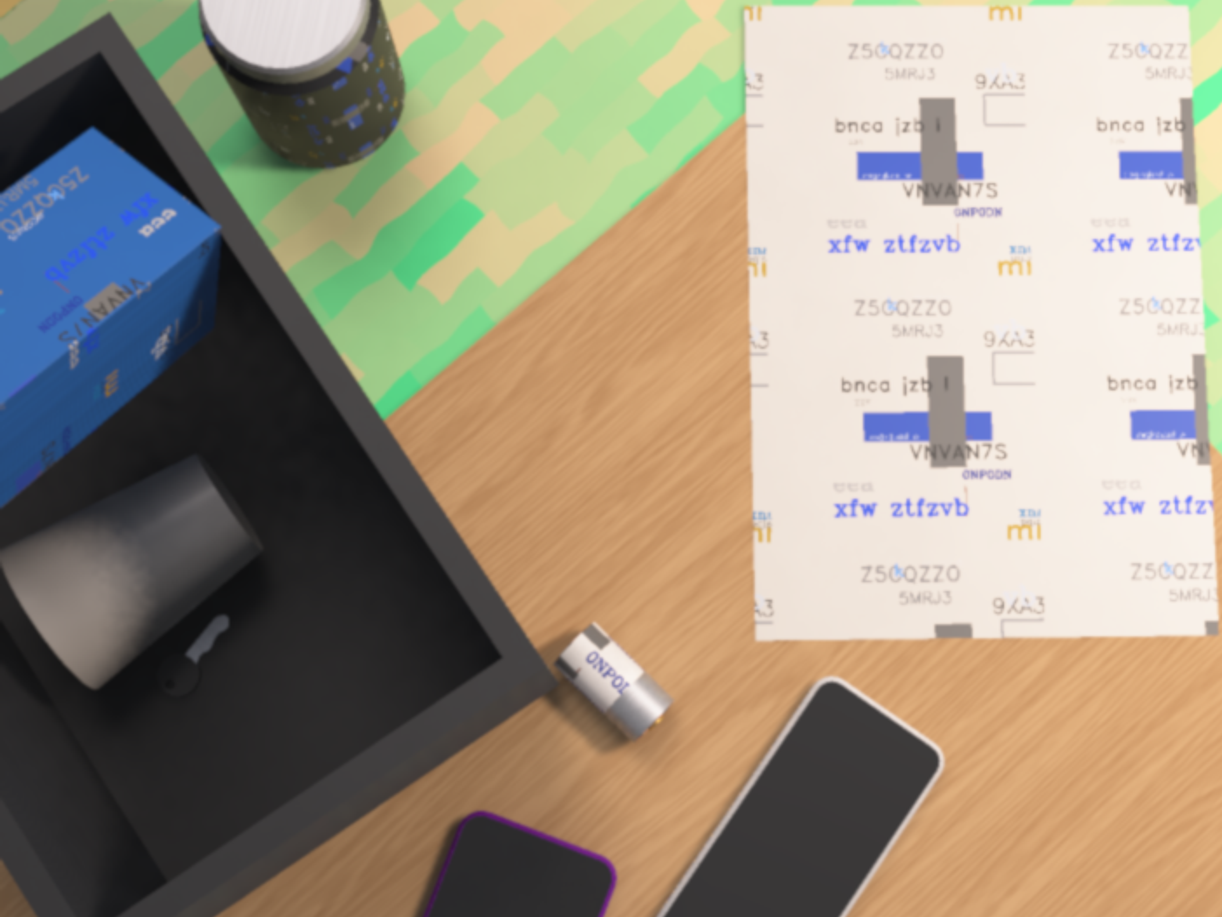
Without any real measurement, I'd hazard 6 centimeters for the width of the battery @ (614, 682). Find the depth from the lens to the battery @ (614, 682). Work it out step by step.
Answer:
True span ≈ 2.5 cm
Edges: (594, 703), (634, 663)
Span in the image = √((634 − 594)² + (703 − 663)²) = 57 px
Focal length ≈ 2120 px
Depth = focal length × true span / span in the image = 2120 × 2.5 / 57 = 93.0 cm
